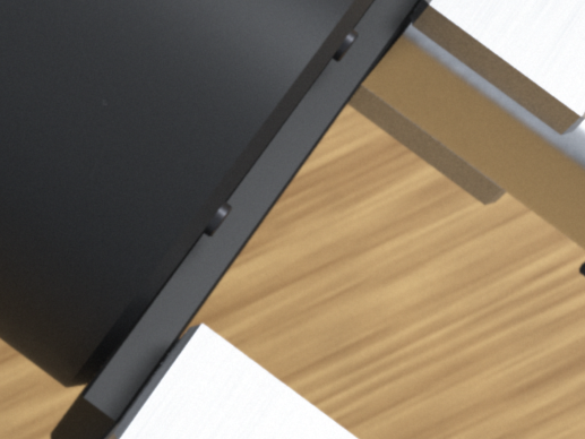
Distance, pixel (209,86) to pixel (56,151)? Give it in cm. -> Looks like 2.1 centimeters.
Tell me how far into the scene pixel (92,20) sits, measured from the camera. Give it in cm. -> 24.1 centimeters from the camera.
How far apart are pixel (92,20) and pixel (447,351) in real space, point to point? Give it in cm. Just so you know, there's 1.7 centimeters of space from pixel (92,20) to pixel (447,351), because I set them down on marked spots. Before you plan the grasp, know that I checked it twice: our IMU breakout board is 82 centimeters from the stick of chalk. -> That 1.7 centimeters doesn't fit this picture. I'd estimate 27.8 centimeters.
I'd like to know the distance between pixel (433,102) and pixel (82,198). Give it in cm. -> About 7.2 centimeters apart.
